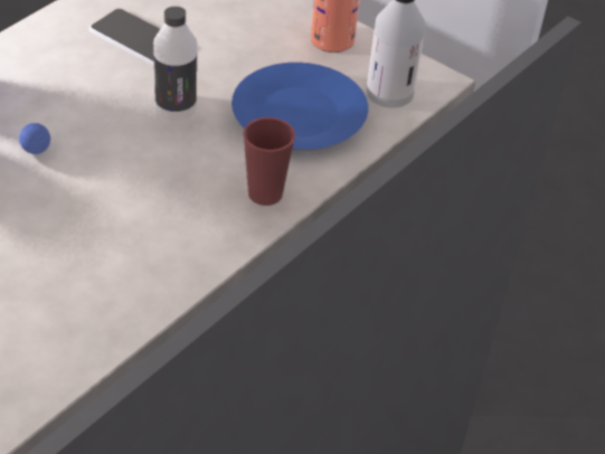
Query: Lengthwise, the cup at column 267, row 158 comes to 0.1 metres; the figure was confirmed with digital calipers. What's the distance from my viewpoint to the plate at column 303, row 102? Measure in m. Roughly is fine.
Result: 1.5 metres
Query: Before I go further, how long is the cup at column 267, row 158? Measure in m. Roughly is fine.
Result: 0.1 metres
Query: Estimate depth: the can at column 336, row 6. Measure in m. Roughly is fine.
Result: 1.5 metres
